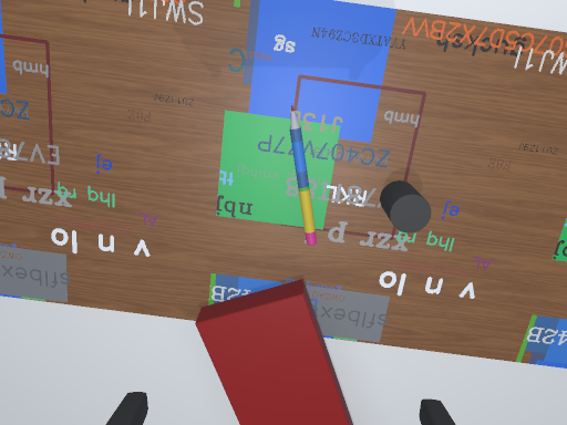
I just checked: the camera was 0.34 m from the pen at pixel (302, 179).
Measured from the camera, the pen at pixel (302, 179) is 0.34 m away.
